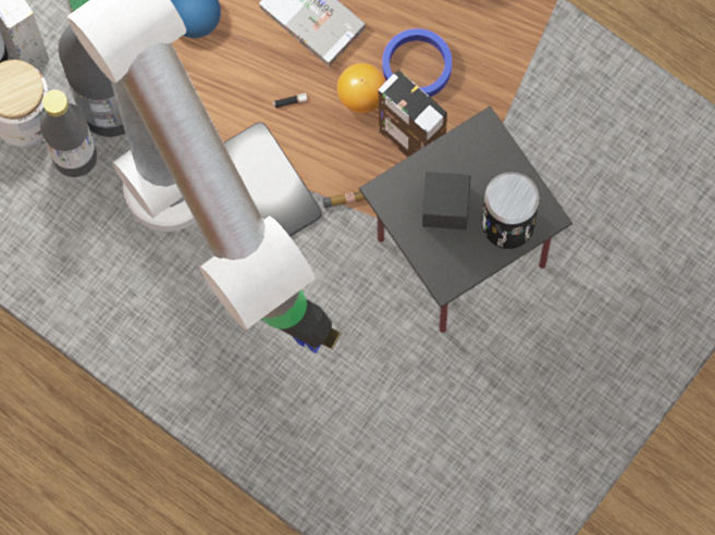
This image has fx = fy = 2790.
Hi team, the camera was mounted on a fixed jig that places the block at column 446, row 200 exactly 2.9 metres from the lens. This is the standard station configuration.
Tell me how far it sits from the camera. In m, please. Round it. 2.9 metres
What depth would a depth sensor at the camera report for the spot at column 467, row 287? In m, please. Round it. 2.9 metres
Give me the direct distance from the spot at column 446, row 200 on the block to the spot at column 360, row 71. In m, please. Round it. 0.3 metres
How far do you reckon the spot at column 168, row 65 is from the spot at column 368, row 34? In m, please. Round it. 0.6 metres
